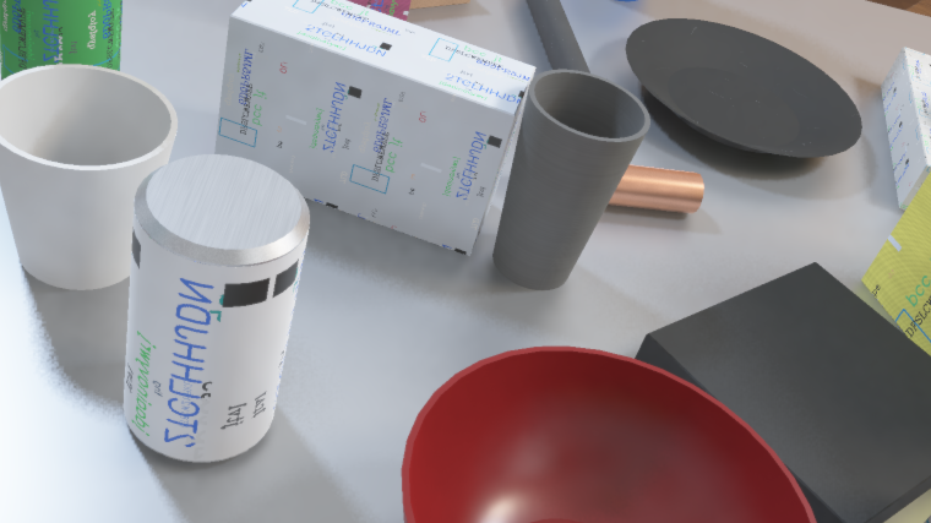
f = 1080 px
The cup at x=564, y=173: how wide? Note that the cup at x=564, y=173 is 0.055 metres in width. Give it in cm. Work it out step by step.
True size: about 5.5 cm, as given
Answer: 5.5 cm
